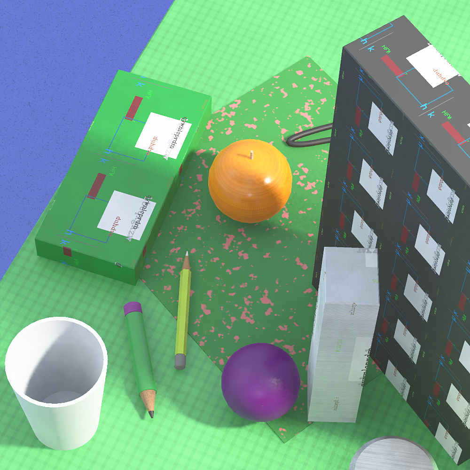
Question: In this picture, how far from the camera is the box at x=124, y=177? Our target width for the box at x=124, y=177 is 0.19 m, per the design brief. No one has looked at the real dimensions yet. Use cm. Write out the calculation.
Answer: True size ≈ 9.4 cm
Edges: (76, 154), (174, 197)
Size in the image = √((174 − 76)² + (197 − 154)²) = 107 px
Focal length ≈ 1540 px
Depth = focal length × true size / size in the image = 1540 × 9.4 / 107 = 135.3 cm
